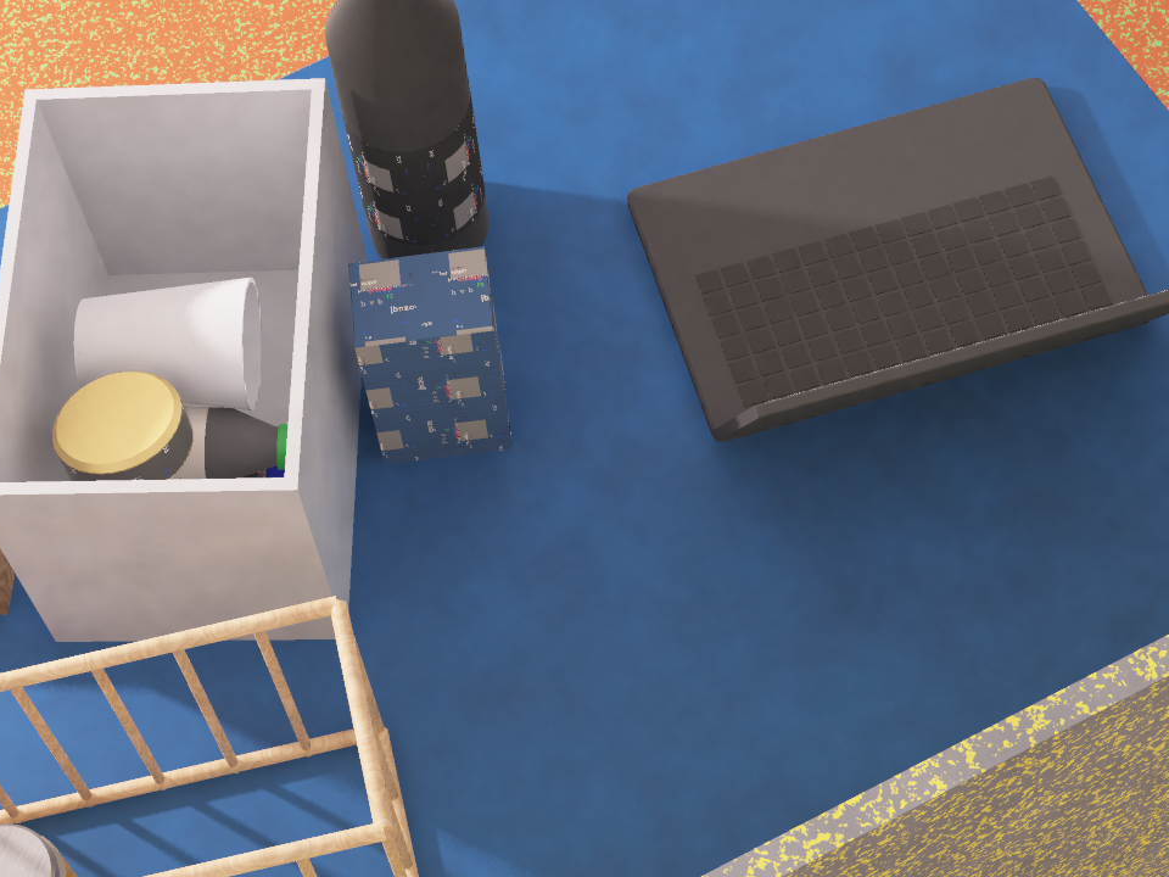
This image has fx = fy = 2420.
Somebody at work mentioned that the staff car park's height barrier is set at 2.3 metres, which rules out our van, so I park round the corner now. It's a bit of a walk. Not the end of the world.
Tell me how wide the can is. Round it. 0.1 metres
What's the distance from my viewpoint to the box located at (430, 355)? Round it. 1.6 metres
